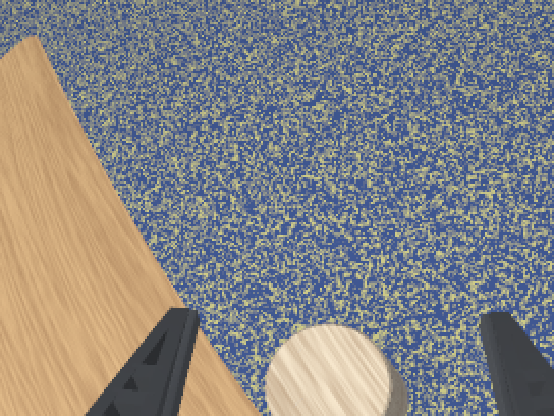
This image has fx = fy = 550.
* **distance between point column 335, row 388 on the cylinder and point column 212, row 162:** 11 cm
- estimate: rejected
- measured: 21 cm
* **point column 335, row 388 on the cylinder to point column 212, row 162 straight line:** 21 cm
